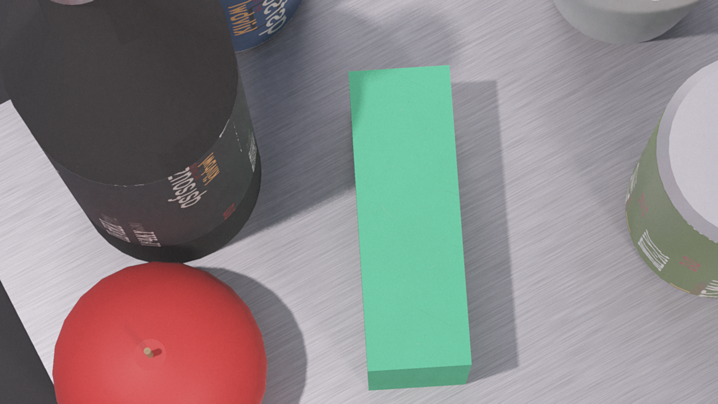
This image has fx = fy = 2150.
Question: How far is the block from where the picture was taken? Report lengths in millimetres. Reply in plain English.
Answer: Around 822 mm.

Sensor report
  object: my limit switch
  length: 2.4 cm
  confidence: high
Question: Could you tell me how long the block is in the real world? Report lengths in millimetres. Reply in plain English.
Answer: My estimate is 128 mm.

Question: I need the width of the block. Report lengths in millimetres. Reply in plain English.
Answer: Approximately 39 mm.

